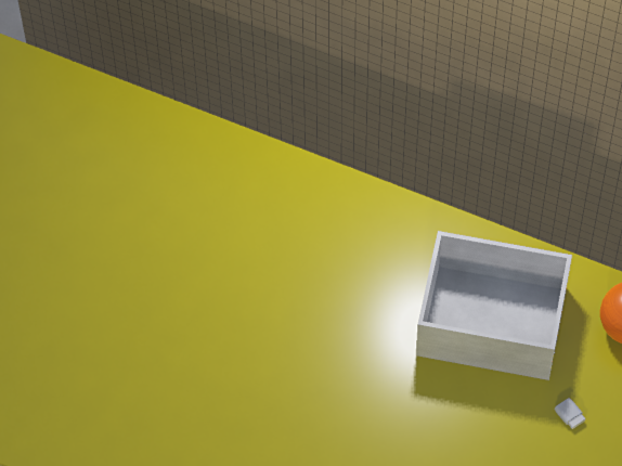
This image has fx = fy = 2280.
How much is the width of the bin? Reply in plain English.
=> The width across the bin works out to 0.18m.
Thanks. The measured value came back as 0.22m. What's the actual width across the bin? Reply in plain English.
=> The width of the bin is 0.22m.
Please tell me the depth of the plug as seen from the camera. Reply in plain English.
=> The z-distance from the camera to the plug is 3.56m.
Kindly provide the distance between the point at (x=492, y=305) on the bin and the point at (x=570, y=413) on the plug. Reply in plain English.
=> A string stretched from the point at (x=492, y=305) on the bin to the point at (x=570, y=413) on the plug would measure 0.23m.
